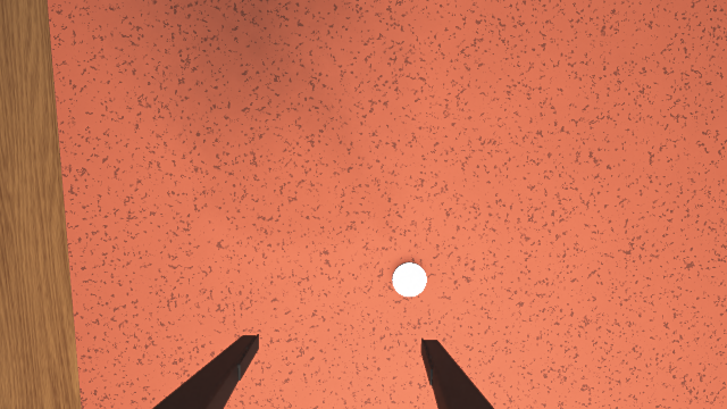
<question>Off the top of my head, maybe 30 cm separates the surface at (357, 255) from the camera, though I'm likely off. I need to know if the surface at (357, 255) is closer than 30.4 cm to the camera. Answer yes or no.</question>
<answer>Yes.</answer>
